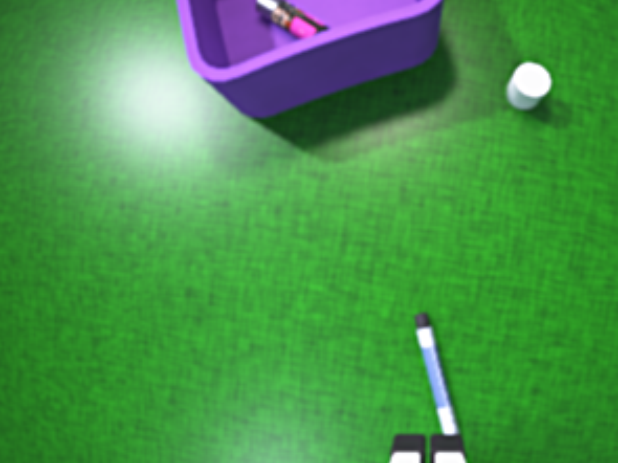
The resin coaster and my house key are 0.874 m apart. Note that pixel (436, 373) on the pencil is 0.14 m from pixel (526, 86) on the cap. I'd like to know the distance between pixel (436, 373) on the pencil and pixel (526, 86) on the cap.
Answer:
It's 0.14 m.
